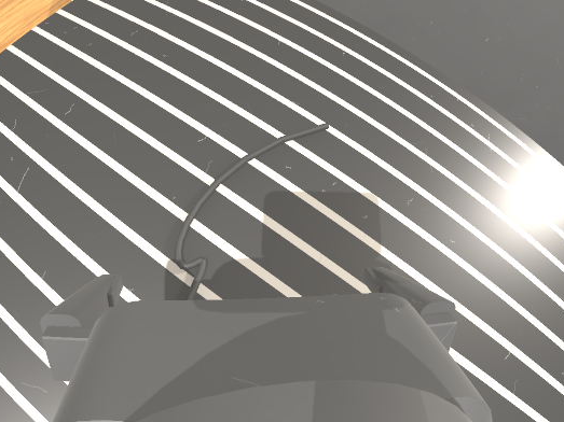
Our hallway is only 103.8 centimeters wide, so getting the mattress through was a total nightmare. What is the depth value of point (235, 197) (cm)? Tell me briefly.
That's 25.4 centimeters.

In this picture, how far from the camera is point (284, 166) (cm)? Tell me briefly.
Looks like 27 centimeters.

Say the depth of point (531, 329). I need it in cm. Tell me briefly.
25.1 centimeters from the camera.

